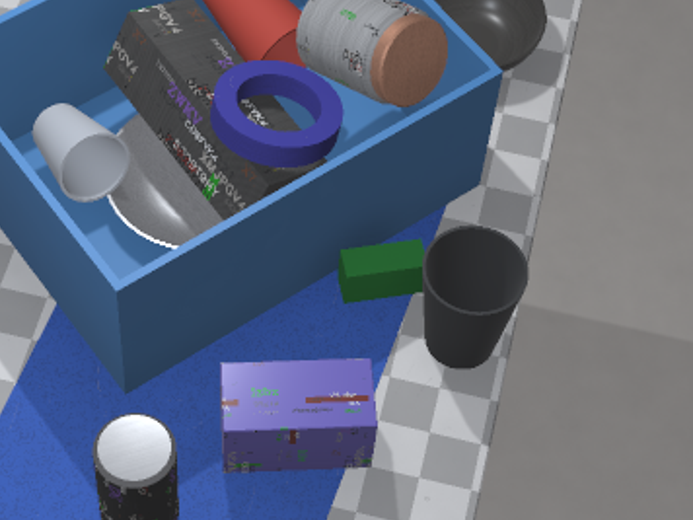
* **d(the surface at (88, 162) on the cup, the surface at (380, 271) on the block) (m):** 0.29
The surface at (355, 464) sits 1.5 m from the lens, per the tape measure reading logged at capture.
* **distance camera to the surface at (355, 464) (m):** 1.5
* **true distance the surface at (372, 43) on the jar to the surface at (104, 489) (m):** 0.43
